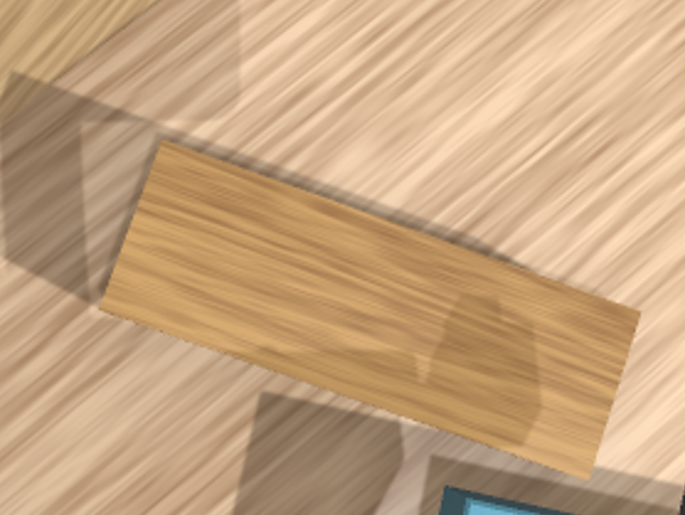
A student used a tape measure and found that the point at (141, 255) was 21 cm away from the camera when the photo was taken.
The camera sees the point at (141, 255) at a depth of 21 cm.
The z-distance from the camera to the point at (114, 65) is 23 cm.
